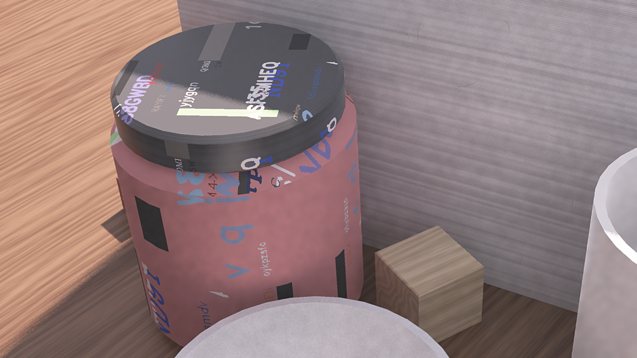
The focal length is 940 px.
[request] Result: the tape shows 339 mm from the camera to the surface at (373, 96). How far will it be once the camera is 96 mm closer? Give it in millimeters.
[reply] 243 mm.
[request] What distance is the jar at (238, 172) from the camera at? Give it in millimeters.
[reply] Around 288 mm.
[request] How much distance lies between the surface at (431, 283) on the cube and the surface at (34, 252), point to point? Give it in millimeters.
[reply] Around 173 mm.
